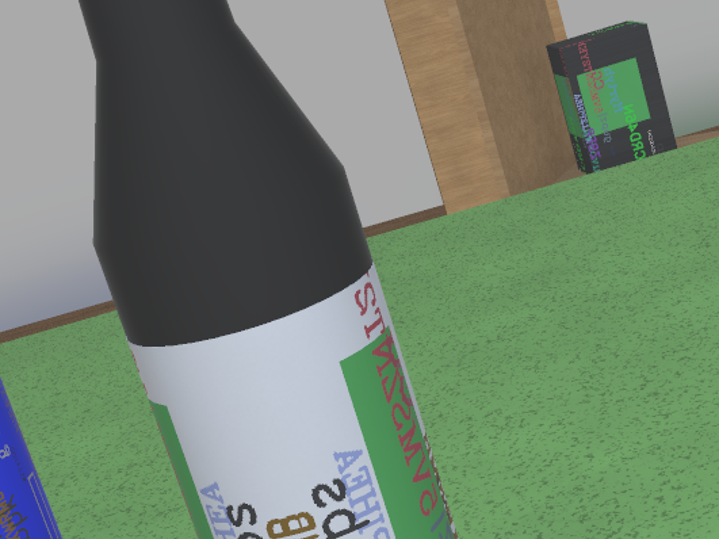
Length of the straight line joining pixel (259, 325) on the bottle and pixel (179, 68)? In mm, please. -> 58mm
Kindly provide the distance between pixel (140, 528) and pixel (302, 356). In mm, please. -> 255mm
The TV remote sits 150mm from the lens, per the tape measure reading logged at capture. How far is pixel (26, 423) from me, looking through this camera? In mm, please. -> 763mm
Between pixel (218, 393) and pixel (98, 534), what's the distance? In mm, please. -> 260mm
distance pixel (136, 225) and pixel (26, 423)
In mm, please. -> 445mm
